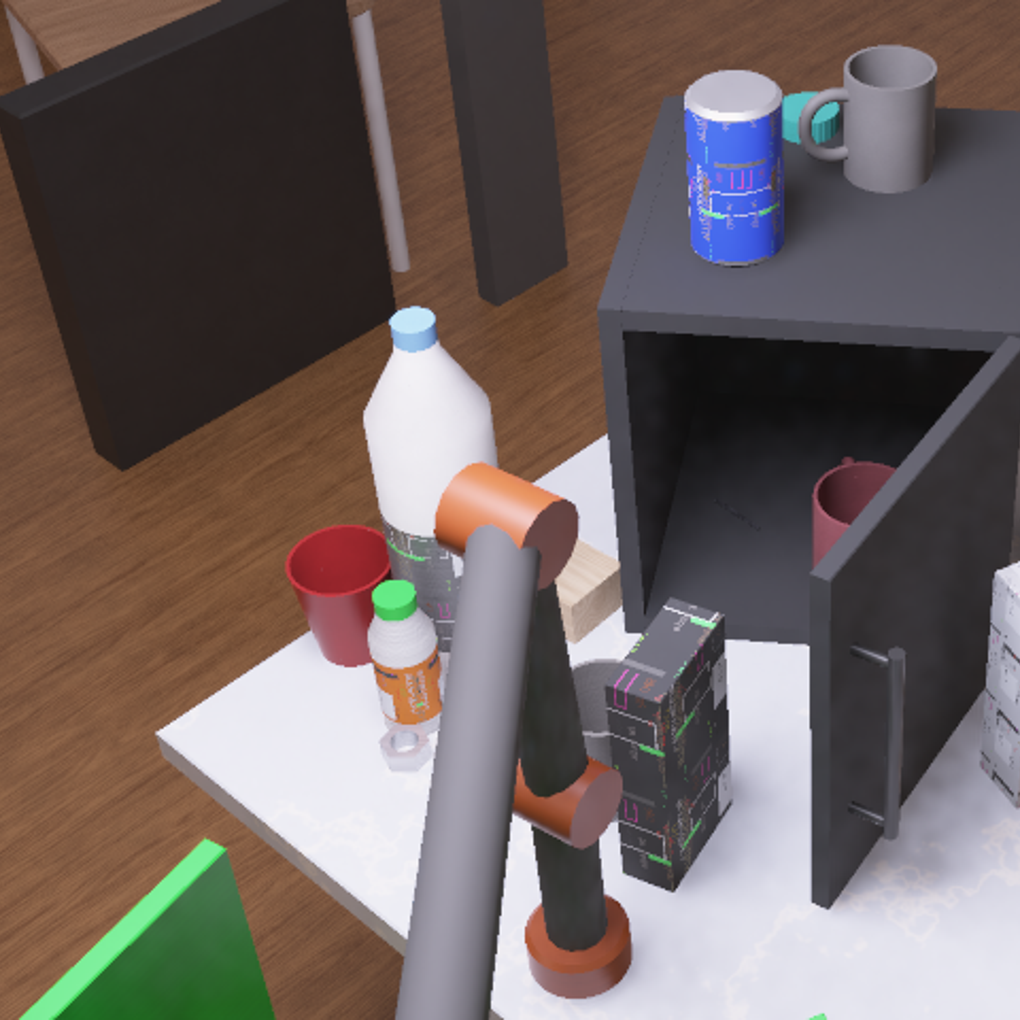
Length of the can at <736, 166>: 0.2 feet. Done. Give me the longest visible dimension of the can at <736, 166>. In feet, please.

0.2 feet

